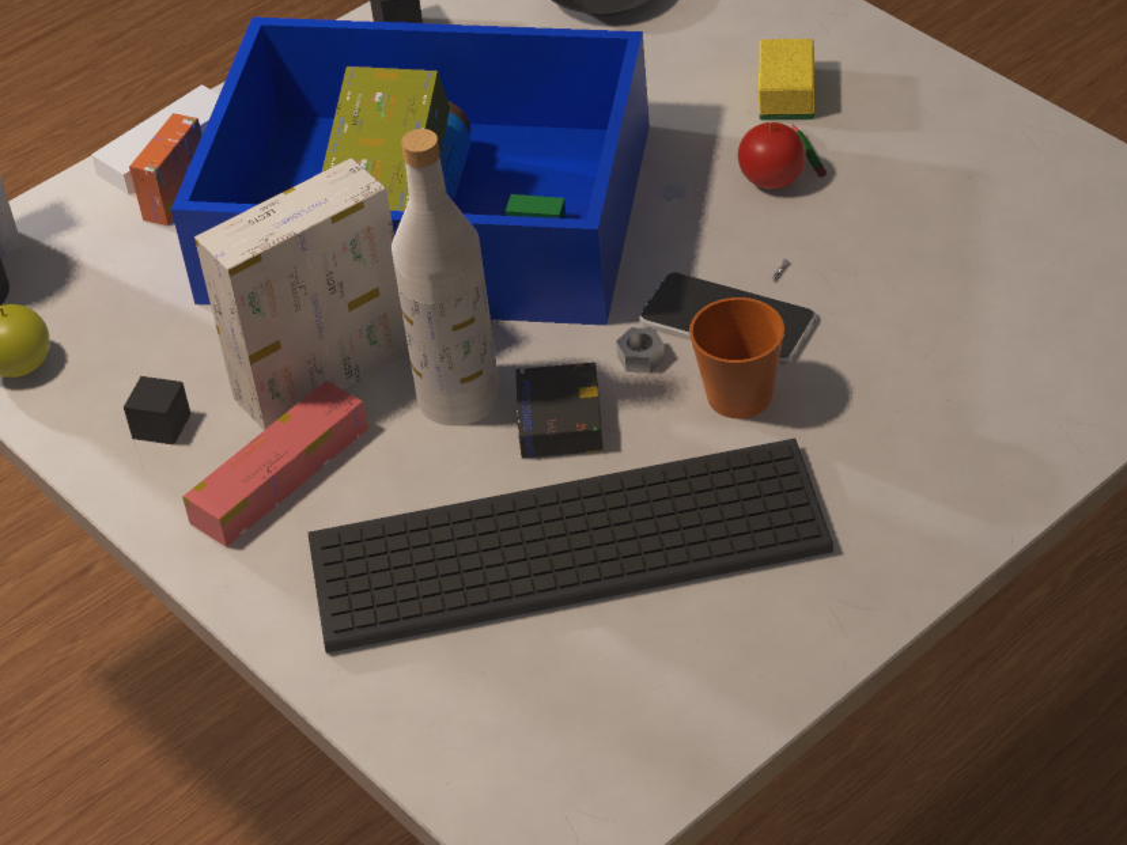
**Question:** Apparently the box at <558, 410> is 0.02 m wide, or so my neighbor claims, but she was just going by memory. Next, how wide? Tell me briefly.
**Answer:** About 0.07 m.

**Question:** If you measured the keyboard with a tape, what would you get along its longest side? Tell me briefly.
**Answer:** It's 0.43 m long.

